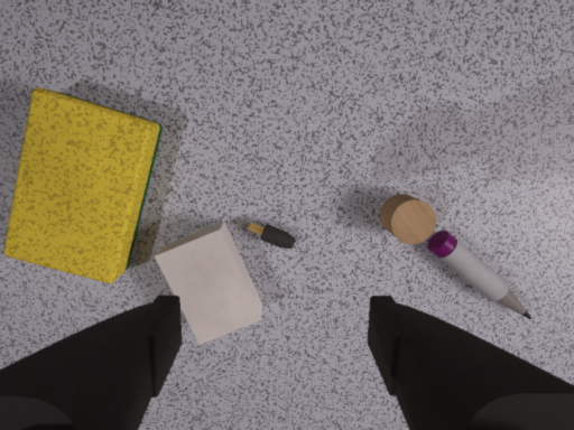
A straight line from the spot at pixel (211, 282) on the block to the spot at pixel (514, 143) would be 0.227 m long.
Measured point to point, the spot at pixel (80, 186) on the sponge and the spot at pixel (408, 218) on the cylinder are 0.203 m apart.
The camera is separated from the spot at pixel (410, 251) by 0.275 m.
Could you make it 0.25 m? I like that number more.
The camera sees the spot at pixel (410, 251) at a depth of 0.275 m.
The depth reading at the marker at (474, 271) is 0.26 m.
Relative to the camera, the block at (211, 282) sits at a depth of 0.246 m.
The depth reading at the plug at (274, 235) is 0.255 m.
